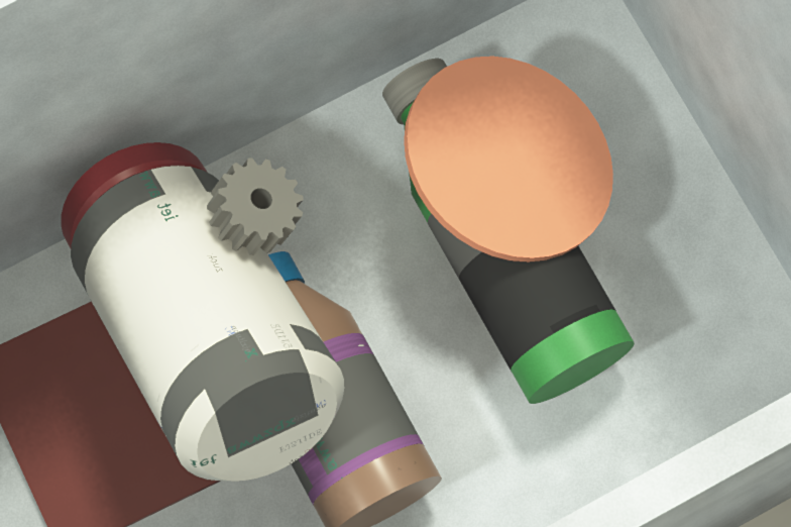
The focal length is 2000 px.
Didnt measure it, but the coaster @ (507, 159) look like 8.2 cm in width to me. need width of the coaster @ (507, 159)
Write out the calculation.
Distance from the camera ~ 80.8 cm
Edge pixels: (429, 80), (586, 237)
Size in pixels = sqrt((586 - 429)**2 + (237 - 80)**2) = 222 px
True size = distance from the camera * size in pixels / focal length = 80.8 * 222 / 2000 = 9.0 cm
